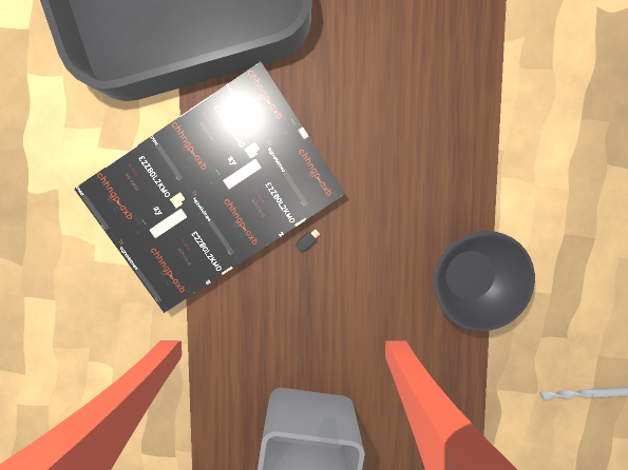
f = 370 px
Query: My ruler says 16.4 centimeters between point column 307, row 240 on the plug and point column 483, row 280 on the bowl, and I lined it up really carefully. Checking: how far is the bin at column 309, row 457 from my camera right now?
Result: Around 33.3 centimeters.
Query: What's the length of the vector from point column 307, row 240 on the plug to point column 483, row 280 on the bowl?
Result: 16.4 centimeters.
